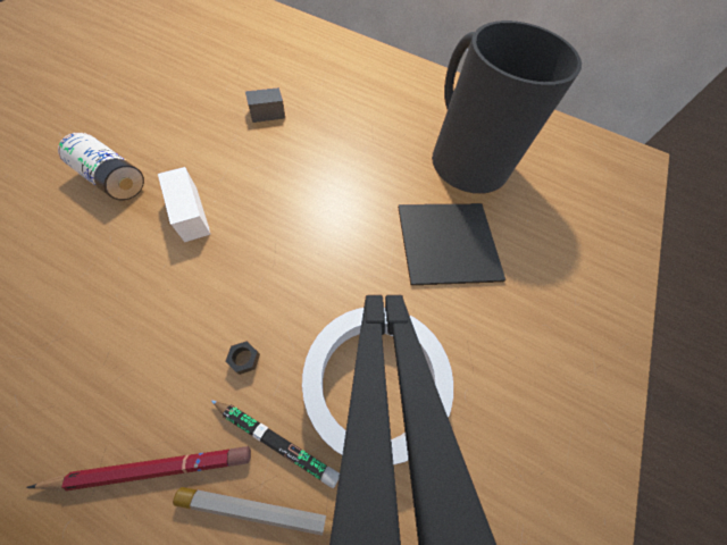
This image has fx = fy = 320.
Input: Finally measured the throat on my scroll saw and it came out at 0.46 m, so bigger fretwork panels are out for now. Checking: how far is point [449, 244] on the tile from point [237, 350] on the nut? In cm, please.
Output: 19.5 centimeters
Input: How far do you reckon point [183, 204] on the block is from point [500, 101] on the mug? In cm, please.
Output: 26 centimeters
